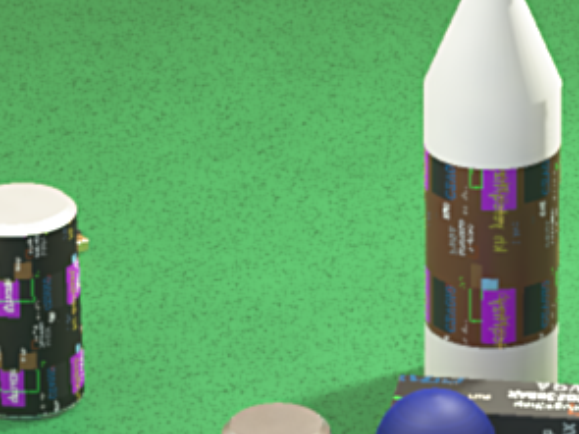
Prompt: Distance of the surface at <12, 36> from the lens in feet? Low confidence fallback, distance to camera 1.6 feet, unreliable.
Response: About 8.9 feet.

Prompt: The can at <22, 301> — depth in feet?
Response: About 7 feet.

